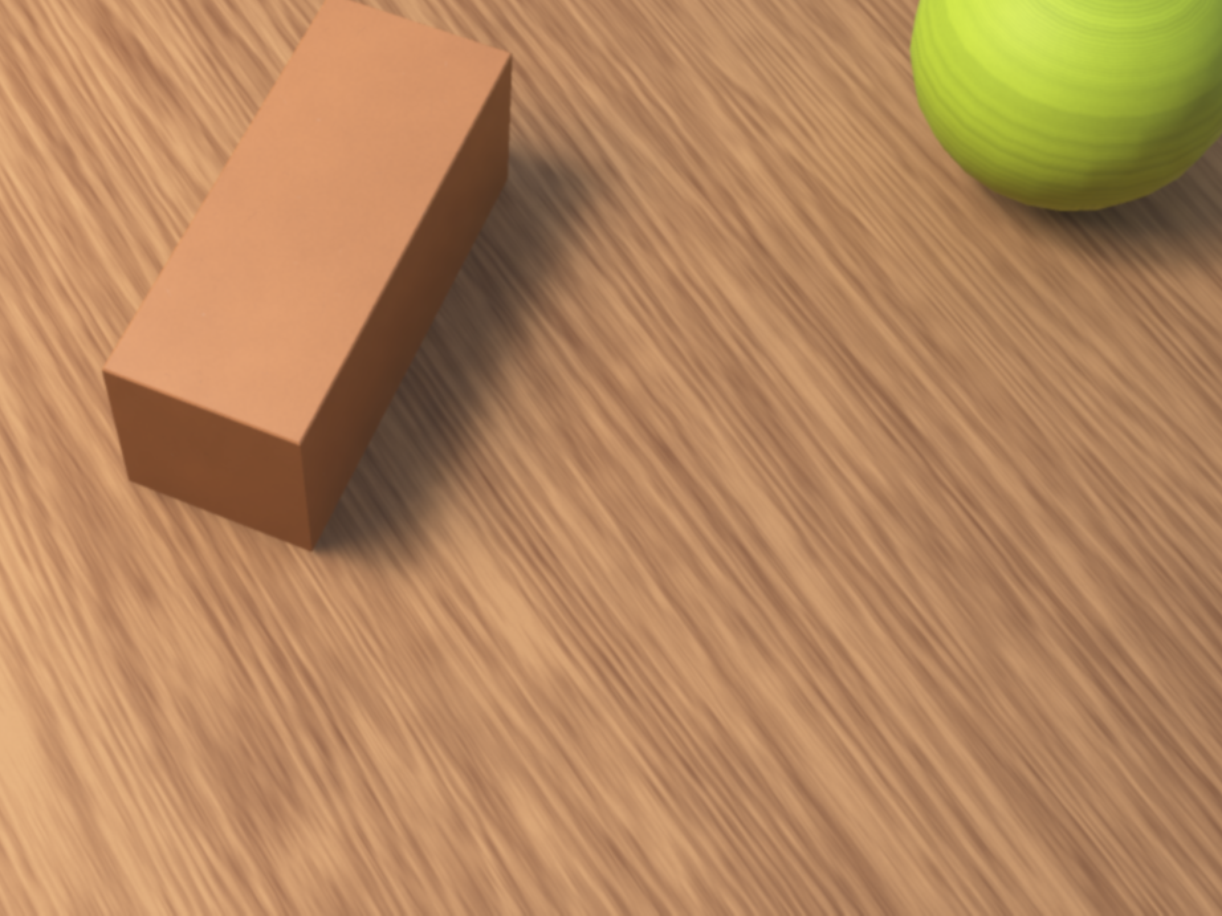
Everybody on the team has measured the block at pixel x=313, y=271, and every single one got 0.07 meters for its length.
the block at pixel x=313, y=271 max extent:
0.07 meters
